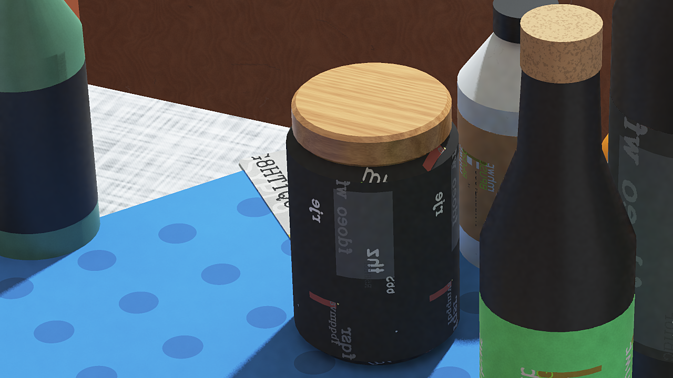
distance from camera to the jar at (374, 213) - 1099 mm
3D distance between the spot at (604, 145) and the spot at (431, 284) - 126 mm
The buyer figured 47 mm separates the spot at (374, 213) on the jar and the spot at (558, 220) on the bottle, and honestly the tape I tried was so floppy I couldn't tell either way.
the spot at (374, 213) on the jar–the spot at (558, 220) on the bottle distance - 165 mm
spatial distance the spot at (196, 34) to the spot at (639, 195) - 536 mm
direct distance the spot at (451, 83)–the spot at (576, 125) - 528 mm
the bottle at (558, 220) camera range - 948 mm
